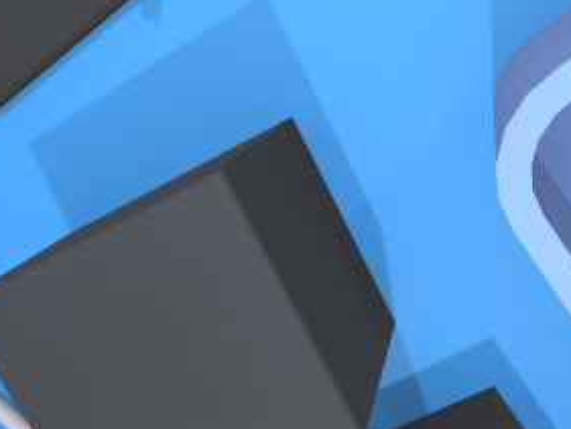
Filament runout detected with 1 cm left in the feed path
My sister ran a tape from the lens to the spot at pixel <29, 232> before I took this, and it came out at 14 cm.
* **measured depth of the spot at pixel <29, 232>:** 14 cm.
